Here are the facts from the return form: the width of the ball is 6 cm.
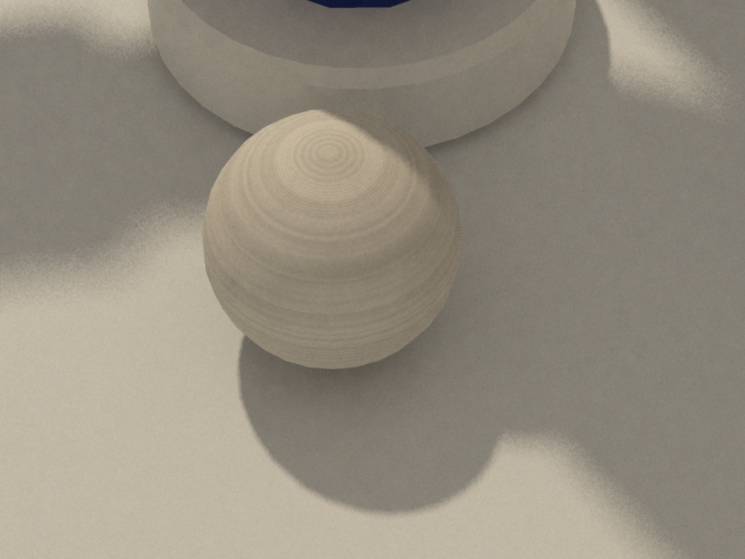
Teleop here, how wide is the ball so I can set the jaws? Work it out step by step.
Physical size ≈ 6.0 cm, as given
There's nothing to calculate: the width is 6.0 cm.
